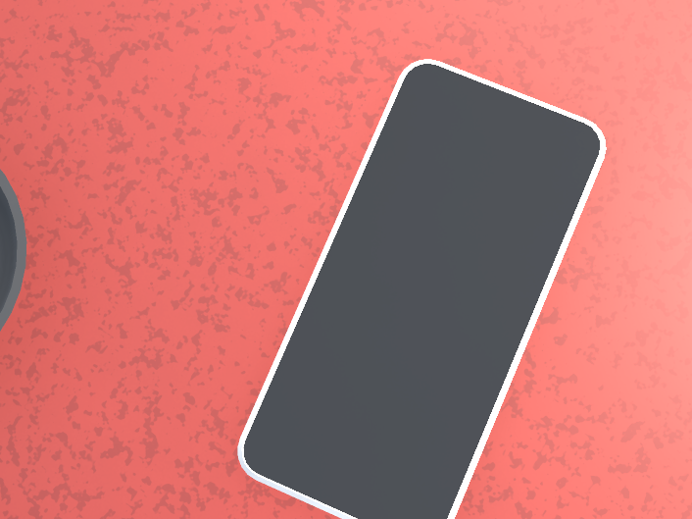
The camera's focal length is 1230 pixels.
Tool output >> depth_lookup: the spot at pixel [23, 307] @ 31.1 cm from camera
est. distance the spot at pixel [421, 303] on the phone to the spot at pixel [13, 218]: 10.1 cm.
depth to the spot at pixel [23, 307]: 31.1 cm.
